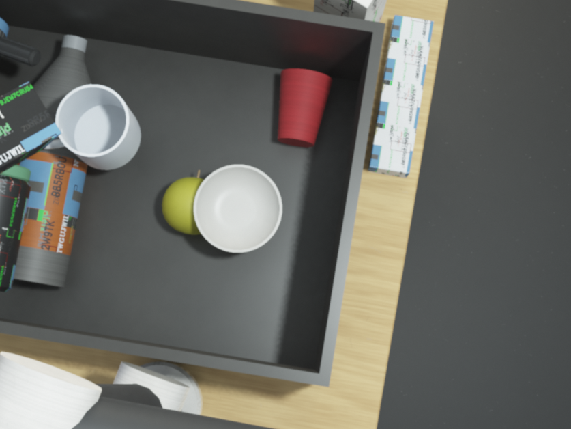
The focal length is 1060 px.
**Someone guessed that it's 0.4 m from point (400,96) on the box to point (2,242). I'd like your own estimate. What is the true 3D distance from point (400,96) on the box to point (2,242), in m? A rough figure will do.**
Approximately 0.5 m

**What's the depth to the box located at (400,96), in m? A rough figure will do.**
Approximately 1.3 m

